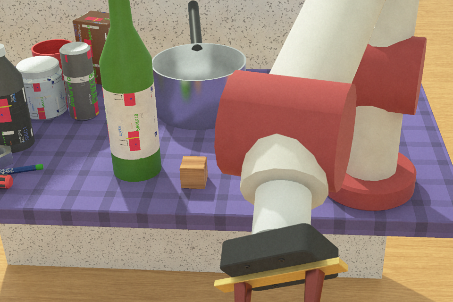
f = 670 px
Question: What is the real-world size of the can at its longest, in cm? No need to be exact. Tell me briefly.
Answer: The overall length of the can works out to 14 centimetres.

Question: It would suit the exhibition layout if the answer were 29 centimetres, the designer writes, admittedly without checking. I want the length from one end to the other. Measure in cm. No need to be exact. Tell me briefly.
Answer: The true length of the can, not its pixel size, is 14 centimetres.

